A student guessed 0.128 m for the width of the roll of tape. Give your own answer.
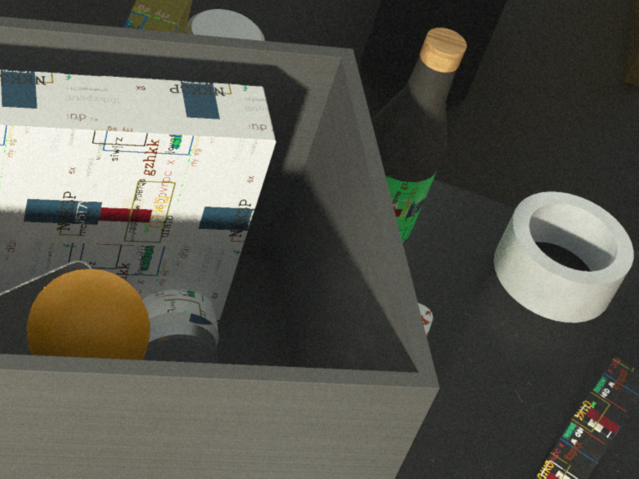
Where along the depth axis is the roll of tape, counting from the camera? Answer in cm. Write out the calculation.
Real size ≈ 10.0 cm
Edge pixels: (506, 229), (619, 285)
Size in pixels = √((619 - 506)² + (285 - 229)²) = 126 px
Focal length ≈ 1490 px
Distance = focal length × real size / size in pixels = 1490 × 10.0 / 126 = 118.3 cm
